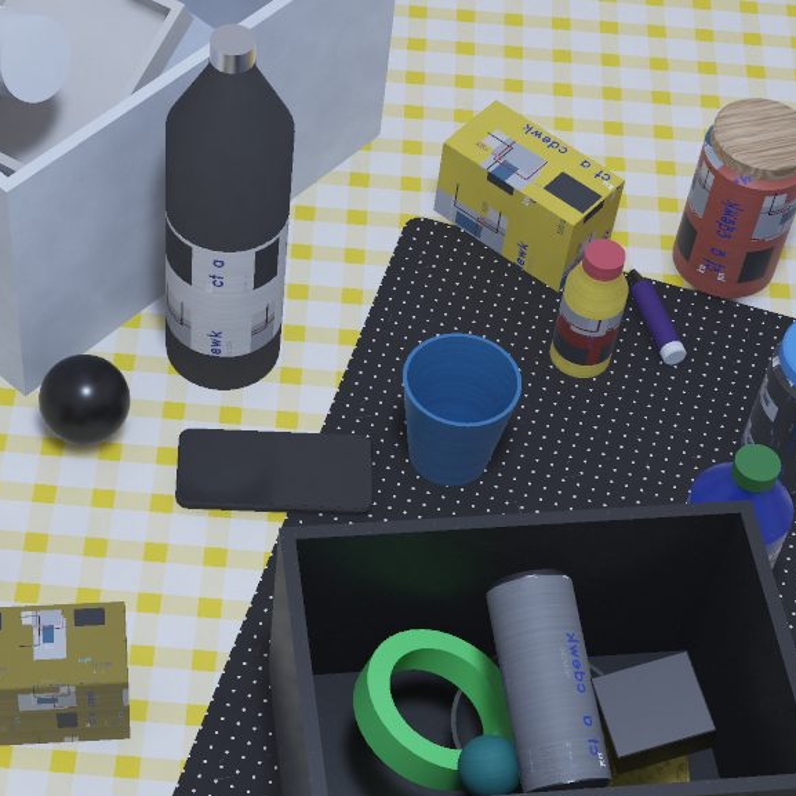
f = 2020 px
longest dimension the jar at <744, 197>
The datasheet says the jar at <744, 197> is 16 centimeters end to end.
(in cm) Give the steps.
Actual size = 16.0 cm (your figure)
No estimate is needed, so the answer is 16.0 cm.
